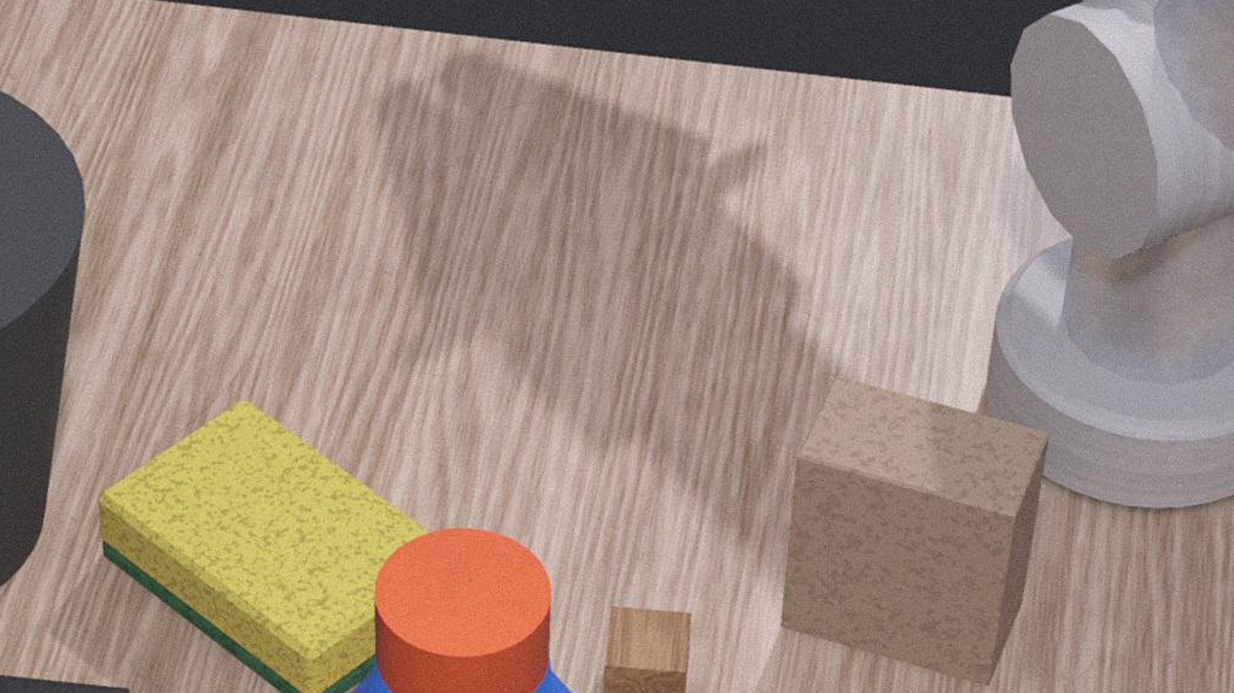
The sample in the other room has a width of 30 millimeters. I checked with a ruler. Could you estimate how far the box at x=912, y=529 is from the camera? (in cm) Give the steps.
Actual size ≈ 6.7 cm
Endpoints: (793, 499), (1028, 562)
Size in pixels = √((1028 − 793)² + (562 − 499)²) = 243 px
Focal length ≈ 3770 px
Depth = focal length × actual size ÷ size in pixels = 3770 × 6.7 ÷ 243 = 103.9 cm
